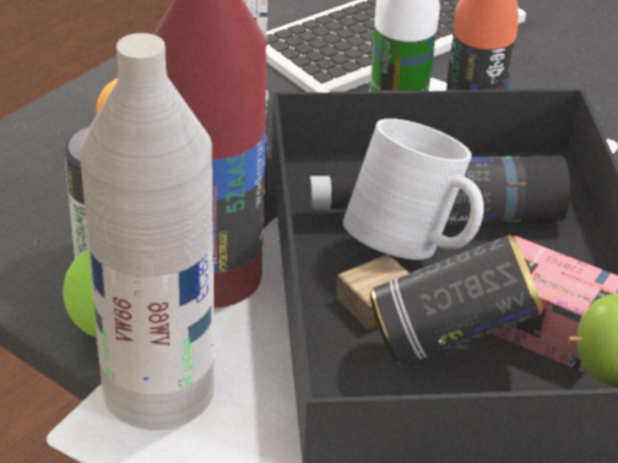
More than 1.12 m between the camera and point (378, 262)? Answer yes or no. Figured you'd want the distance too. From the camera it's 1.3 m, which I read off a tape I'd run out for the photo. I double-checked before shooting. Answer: yes
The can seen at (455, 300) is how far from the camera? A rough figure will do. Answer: 1.16 m
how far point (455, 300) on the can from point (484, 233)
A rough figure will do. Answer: 0.26 m
